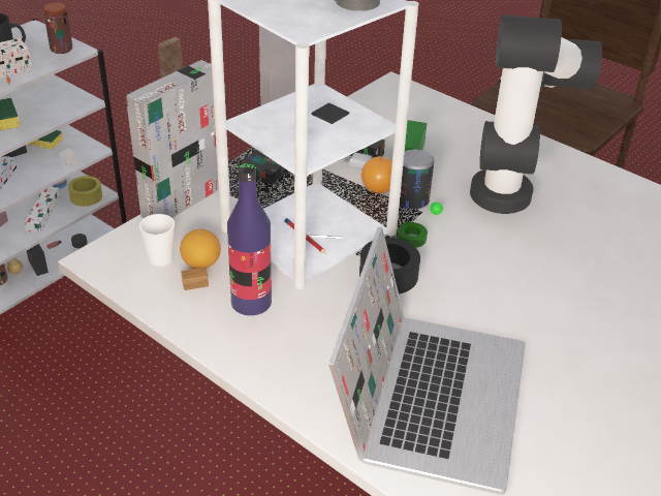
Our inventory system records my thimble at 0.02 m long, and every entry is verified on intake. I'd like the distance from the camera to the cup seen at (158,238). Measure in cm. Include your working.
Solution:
Actual size ≈ 10.1 cm
Endpoints: (156, 214), (156, 266)
Size in pixels = 266 - 214 = 52 px
Focal length ≈ 910 px
Depth = focal length · actual size / size in pixels = 910 · 10.1 / 52 = 176.8 cm
